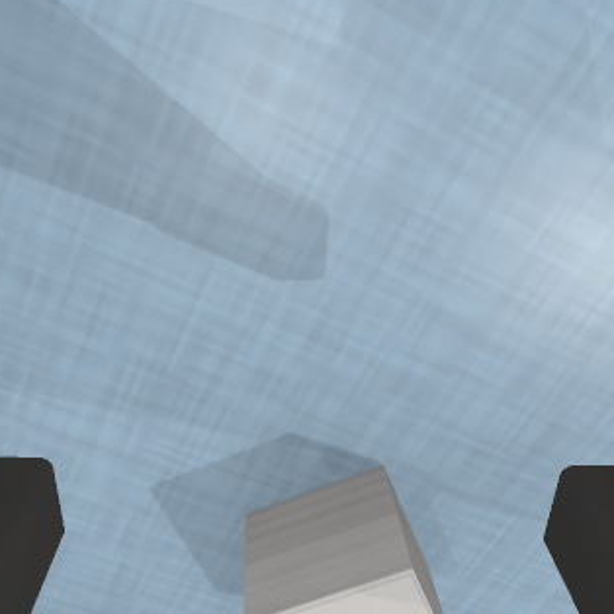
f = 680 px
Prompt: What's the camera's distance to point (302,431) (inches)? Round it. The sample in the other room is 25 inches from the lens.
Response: 6

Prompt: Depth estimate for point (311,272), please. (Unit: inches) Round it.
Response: 5

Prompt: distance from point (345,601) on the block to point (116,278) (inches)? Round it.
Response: 3

